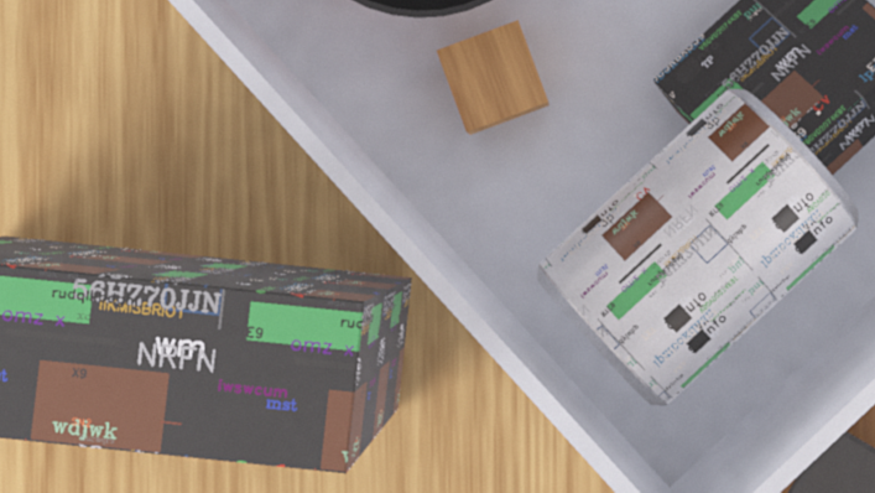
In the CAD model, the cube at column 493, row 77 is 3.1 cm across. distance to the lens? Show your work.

True span ≈ 3.1 cm (as stated)
Edge pixels: (451, 93), (534, 62)
Span in pixels = √((534 − 451)² + (93 − 62)²) = 89 px
Focal length ≈ 2140 px
Depth = focal length × true span ÷ span in pixels = 2140 × 3.1 ÷ 89 = 74.5 cm
